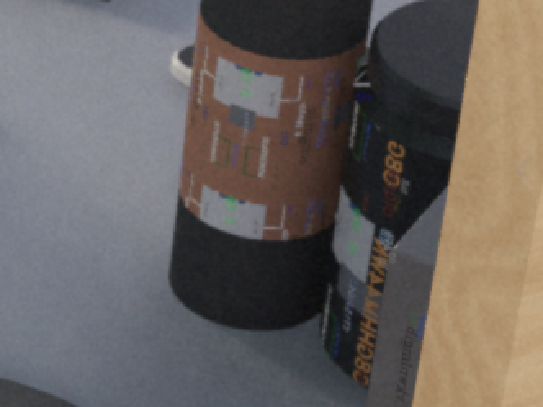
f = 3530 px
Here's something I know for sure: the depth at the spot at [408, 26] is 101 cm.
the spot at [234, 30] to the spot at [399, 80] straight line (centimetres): 5.4
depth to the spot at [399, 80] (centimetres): 98.6
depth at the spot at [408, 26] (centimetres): 101
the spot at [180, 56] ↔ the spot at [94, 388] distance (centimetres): 18.1
